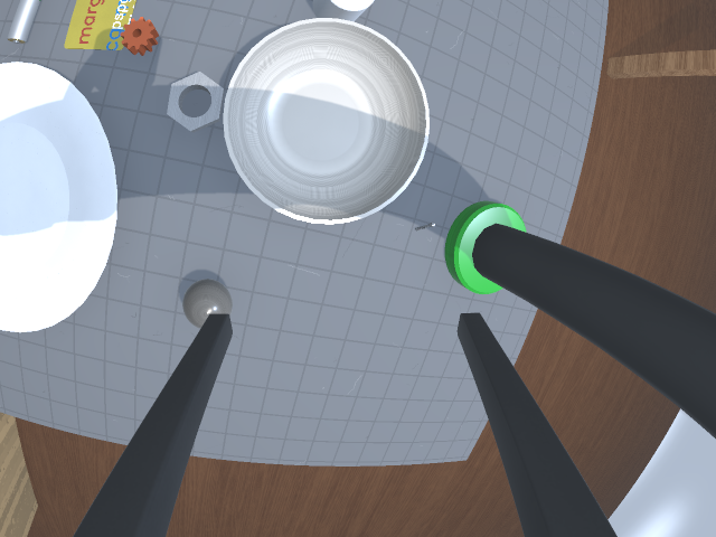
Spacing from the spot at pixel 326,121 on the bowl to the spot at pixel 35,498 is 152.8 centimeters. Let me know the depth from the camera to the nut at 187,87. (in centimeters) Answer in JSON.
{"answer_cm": 17.5}
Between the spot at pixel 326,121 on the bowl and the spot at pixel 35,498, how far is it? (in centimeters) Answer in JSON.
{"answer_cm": 152.8}
